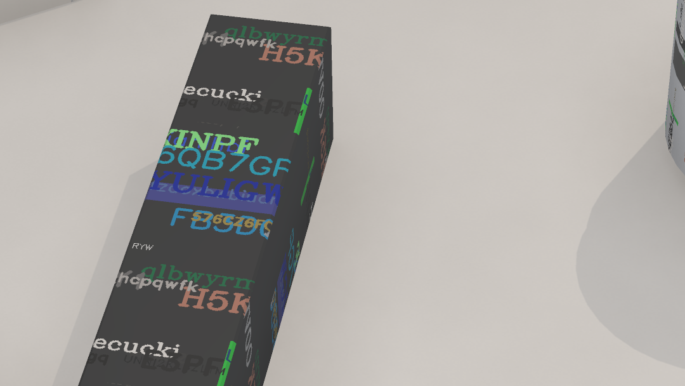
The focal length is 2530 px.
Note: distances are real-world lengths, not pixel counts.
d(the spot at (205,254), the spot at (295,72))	8.2 centimeters.
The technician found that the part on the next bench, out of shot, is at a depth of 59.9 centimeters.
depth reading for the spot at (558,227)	77.6 centimeters.
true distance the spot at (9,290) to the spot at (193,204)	7.6 centimeters.
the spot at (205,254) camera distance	70.2 centimeters.
